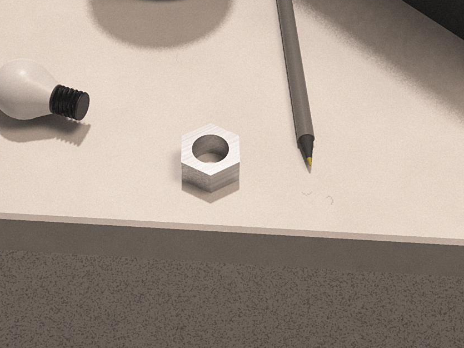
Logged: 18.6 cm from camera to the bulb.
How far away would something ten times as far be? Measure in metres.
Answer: 1.86 metres
